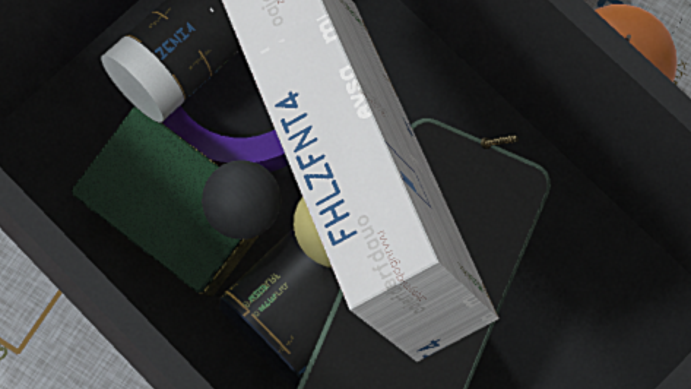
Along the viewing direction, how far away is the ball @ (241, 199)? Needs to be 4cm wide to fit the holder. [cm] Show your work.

Actual span ≈ 3.8 cm
Opposite edges: (202, 200), (279, 200)
Apparent span = 279 − 202 = 77 px
Focal length ≈ 1850 px
Distance from the camera = focal length × actual span / apparent span = 1850 × 3.8 / 77 = 91.3 cm
